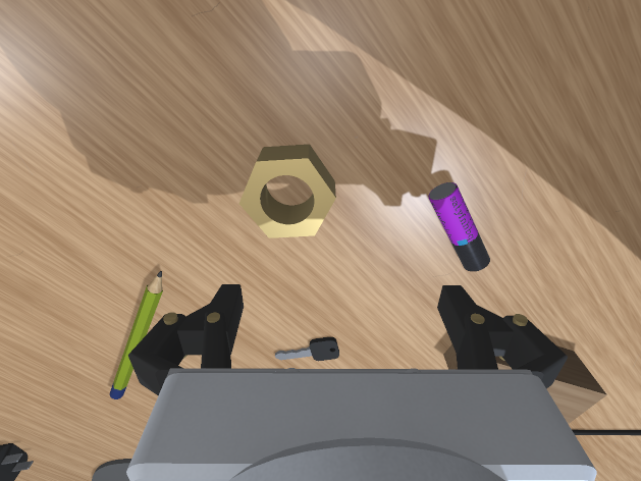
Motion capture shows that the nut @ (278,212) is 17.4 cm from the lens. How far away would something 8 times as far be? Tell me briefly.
That would be 139.2 cm.

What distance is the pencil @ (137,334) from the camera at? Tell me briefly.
The depth is 22.3 cm.

